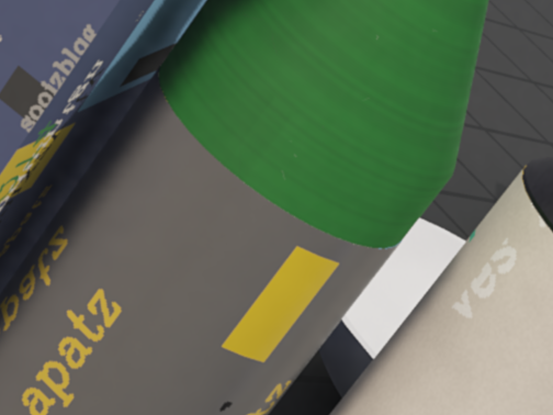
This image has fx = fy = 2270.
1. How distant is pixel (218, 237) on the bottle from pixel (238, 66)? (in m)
0.031
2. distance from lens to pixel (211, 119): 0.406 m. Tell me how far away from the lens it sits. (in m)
0.406
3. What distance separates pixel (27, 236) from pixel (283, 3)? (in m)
0.086
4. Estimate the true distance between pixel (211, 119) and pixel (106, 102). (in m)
0.037
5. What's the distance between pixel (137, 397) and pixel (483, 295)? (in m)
0.067
